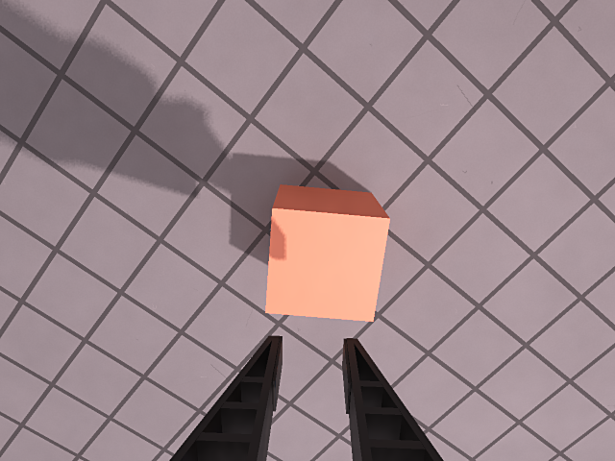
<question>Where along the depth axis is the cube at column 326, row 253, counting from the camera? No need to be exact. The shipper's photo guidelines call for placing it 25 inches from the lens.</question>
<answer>~7 inches</answer>
